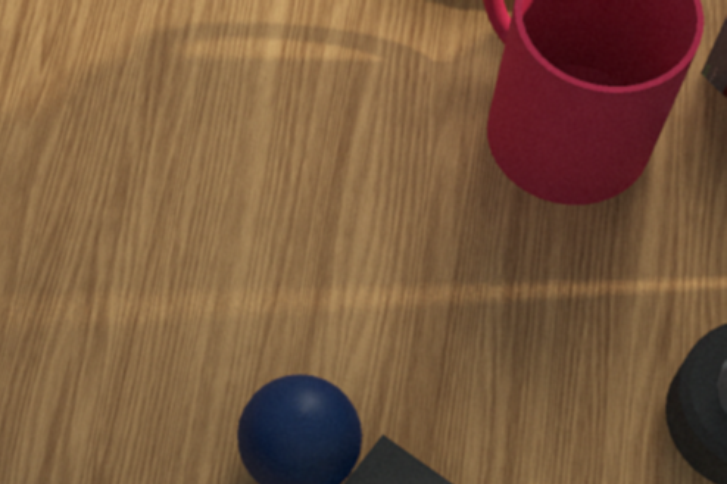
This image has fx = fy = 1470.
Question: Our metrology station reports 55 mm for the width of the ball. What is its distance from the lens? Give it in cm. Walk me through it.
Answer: Actual size = 5.5 cm (from the question)
Edges: (255, 393), (343, 480)
Apparent size = sqrt((343 - 255)**2 + (480 - 393)**2) = 124 px
Depth = focal length * actual size / apparent size = 1470 * 5.5 / 124 = 65.2 cm
